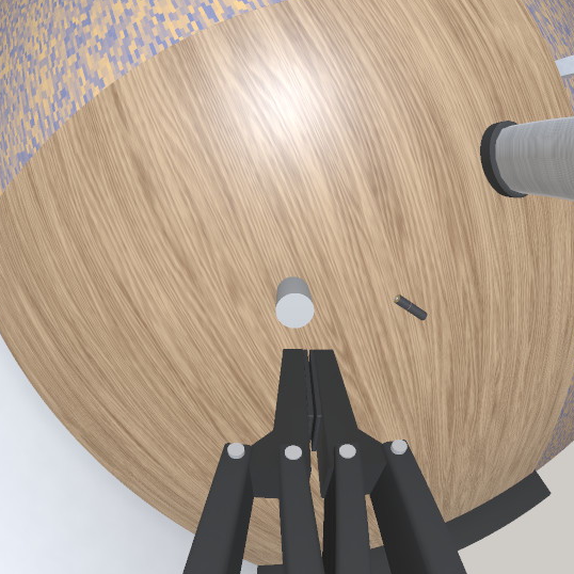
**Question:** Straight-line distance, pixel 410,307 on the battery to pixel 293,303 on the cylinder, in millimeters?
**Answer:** About 132 millimetres.

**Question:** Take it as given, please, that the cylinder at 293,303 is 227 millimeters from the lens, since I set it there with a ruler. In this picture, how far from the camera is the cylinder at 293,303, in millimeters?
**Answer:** 227 millimetres.

